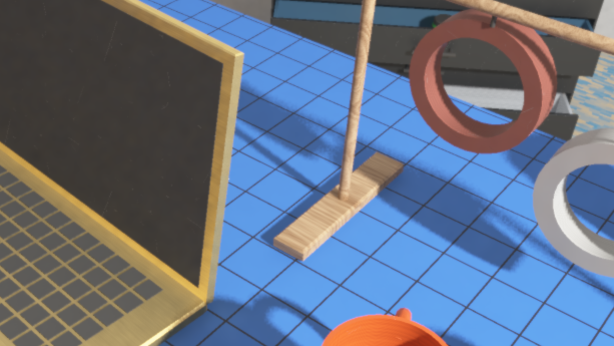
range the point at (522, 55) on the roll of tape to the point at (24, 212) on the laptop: 41 cm
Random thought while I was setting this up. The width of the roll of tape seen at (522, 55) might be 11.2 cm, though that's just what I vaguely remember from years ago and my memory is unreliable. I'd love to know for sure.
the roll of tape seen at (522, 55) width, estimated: 10.4 cm
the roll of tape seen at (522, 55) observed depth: 54.8 cm
